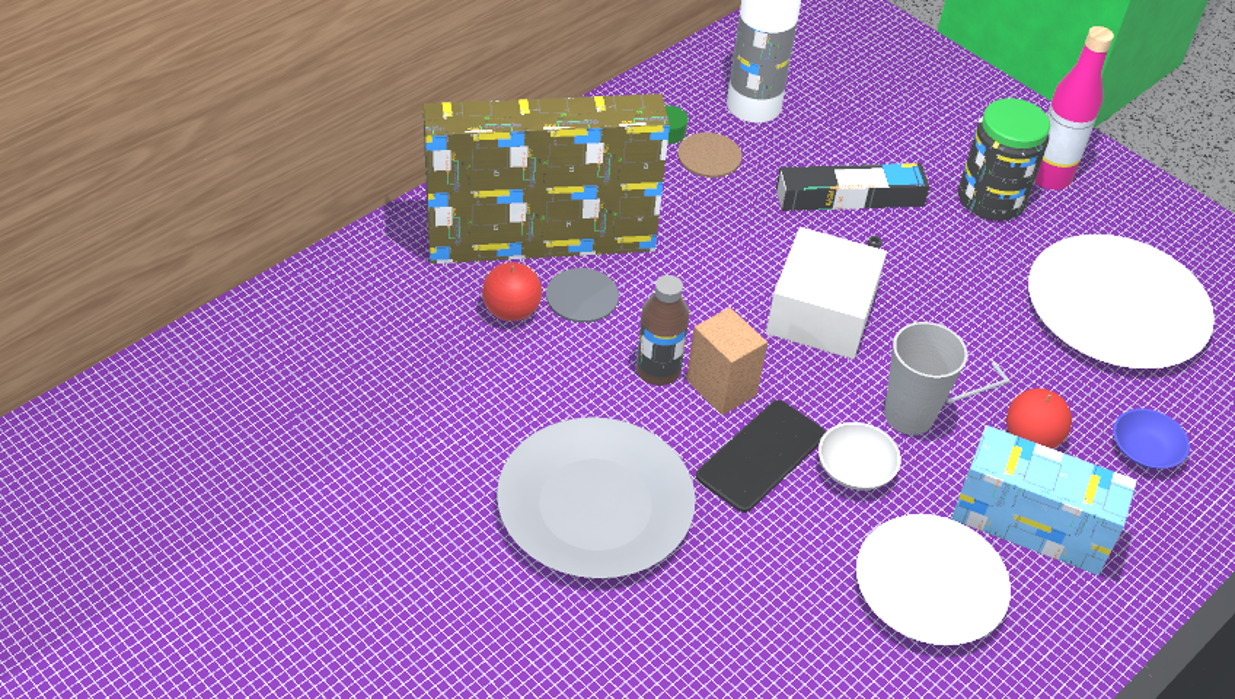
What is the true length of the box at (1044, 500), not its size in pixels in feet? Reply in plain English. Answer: The true length of the box at (1044, 500), not its pixel size, is 0.5 ft.
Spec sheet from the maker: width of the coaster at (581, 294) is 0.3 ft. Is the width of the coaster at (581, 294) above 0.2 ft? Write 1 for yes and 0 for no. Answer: 1
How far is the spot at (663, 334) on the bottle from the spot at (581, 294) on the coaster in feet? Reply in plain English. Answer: The spot at (663, 334) on the bottle and the spot at (581, 294) on the coaster are 0.6 ft apart.
